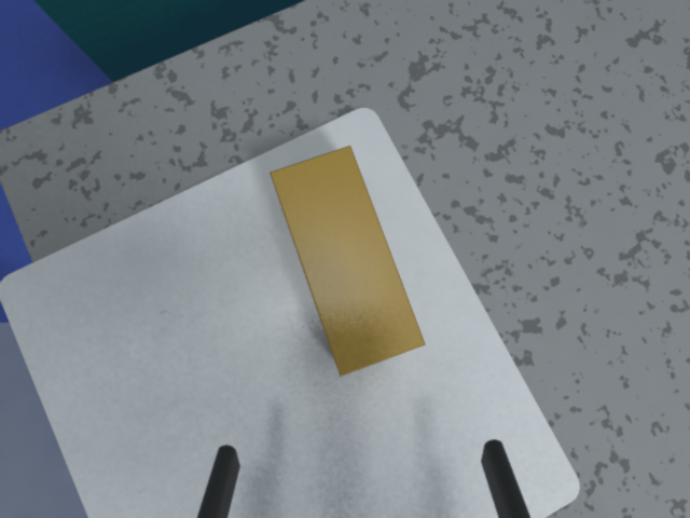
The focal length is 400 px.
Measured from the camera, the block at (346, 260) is 0.224 m away.
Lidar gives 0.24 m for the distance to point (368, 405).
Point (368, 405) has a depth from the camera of 0.24 m.
